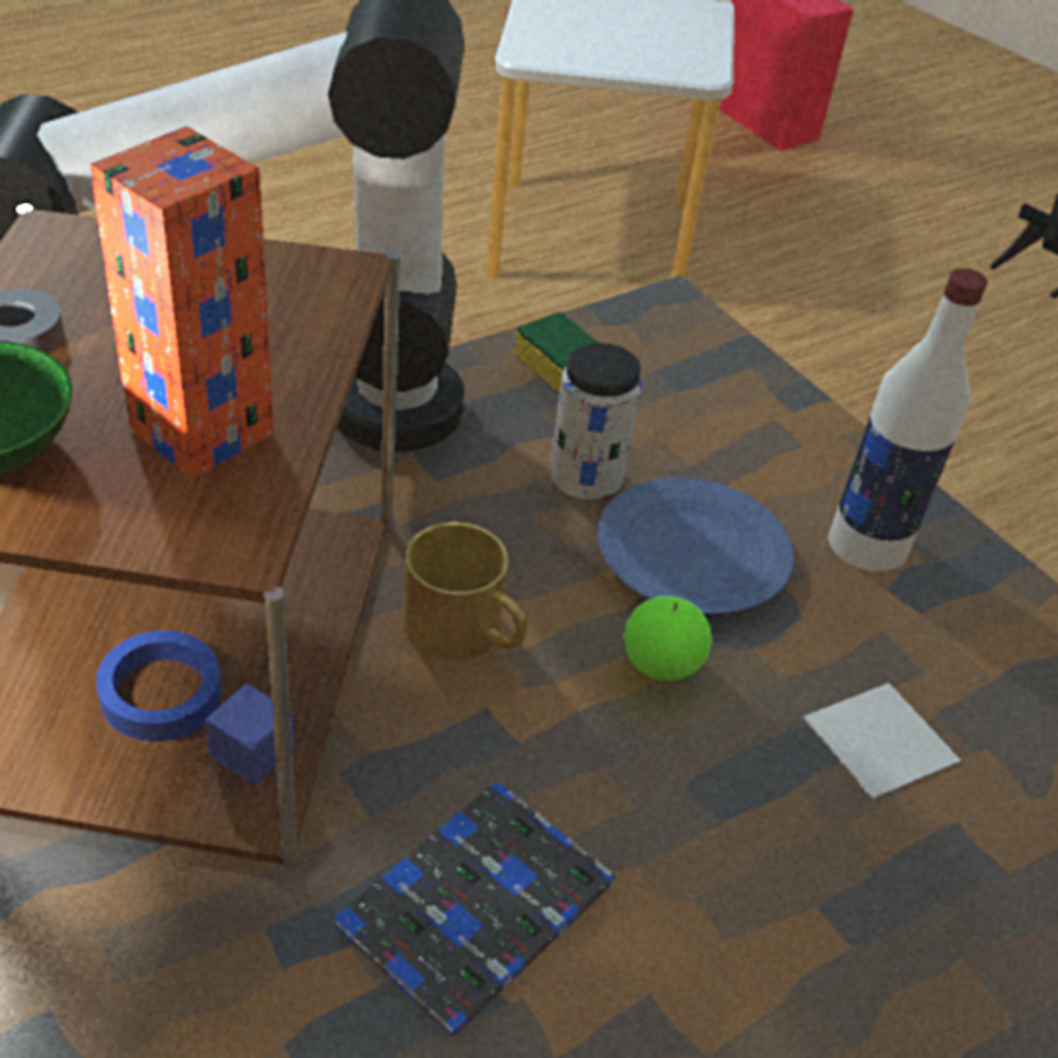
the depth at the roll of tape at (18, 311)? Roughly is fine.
Approx. 101 cm

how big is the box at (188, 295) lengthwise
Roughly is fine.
Approx. 21 cm

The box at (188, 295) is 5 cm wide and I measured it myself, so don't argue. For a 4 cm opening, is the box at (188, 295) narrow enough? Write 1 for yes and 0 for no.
0

